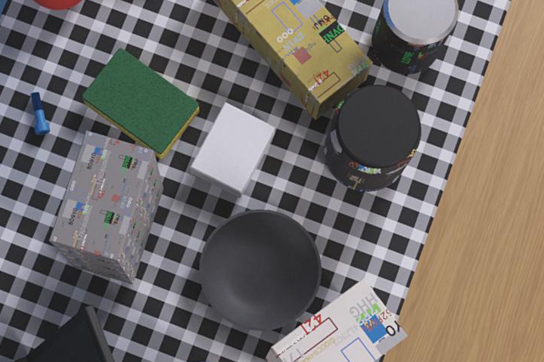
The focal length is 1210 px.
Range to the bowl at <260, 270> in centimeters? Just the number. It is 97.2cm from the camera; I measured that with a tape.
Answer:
97.2
